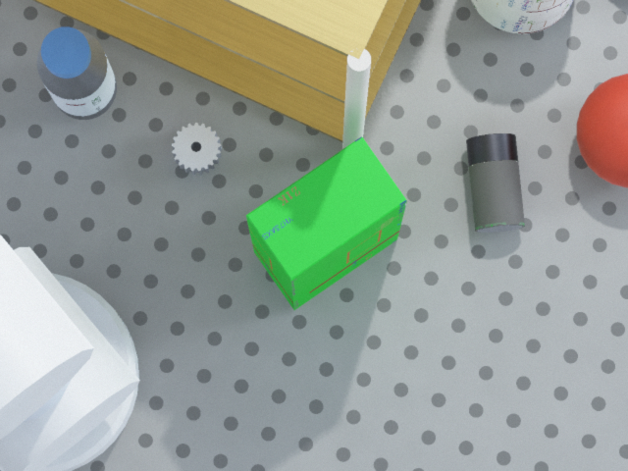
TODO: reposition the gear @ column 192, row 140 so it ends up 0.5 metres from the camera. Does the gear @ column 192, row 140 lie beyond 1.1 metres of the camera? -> yep
